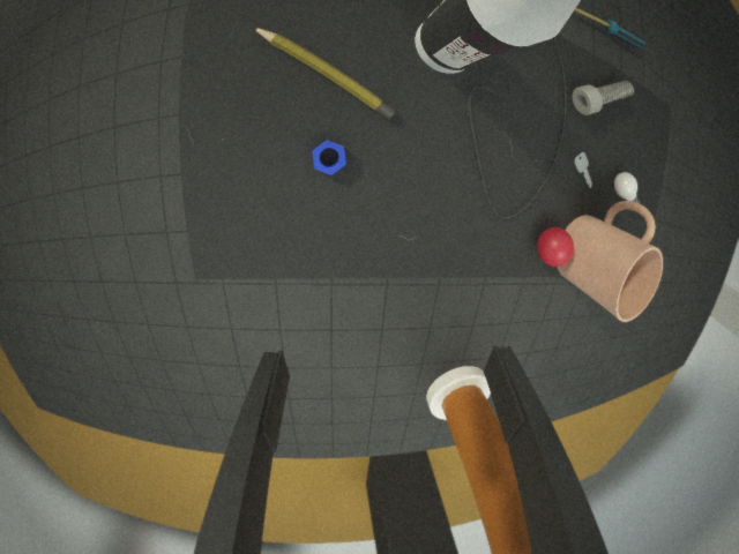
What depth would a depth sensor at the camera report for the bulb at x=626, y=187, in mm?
259 millimetres.

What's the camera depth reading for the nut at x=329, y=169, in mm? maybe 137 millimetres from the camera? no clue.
234 millimetres.

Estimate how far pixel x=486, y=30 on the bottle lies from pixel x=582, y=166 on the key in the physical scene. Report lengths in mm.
229 millimetres.

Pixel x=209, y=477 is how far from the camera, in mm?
1864 millimetres.

